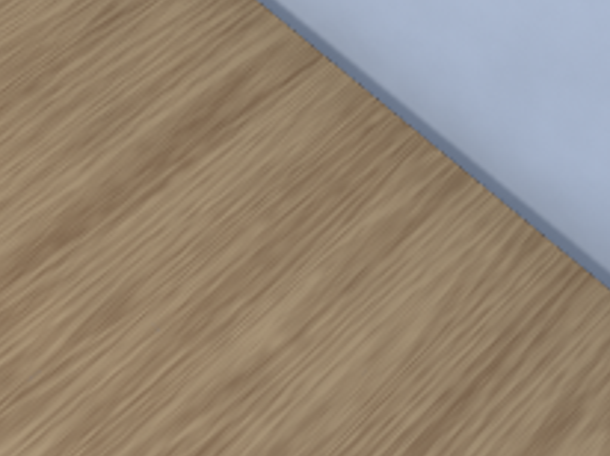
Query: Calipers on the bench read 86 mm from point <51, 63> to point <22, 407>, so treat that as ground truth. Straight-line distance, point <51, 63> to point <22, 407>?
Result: I'll go with the given 86 mm.
